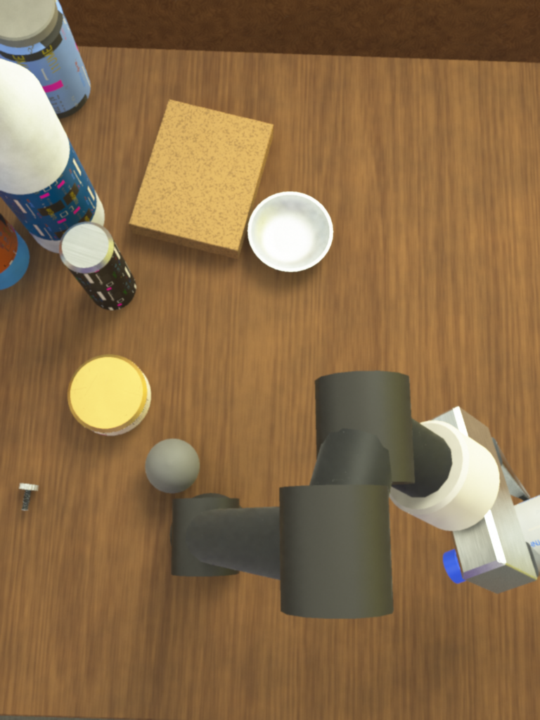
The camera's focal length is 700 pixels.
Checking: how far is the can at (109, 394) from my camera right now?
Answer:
~0.747 metres
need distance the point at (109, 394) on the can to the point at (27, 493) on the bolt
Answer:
~0.136 metres
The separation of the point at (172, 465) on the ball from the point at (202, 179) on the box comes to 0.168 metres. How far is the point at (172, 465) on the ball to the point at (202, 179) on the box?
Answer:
0.168 metres
